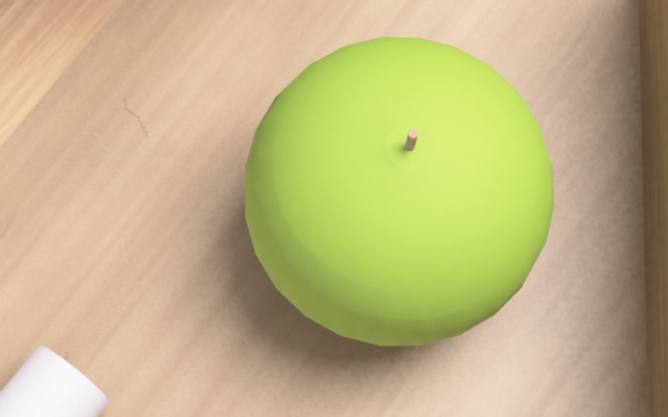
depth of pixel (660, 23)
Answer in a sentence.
In camera coordinates, pixel (660, 23) has a depth of 54 cm.
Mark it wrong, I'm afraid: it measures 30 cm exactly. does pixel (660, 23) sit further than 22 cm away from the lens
Yep
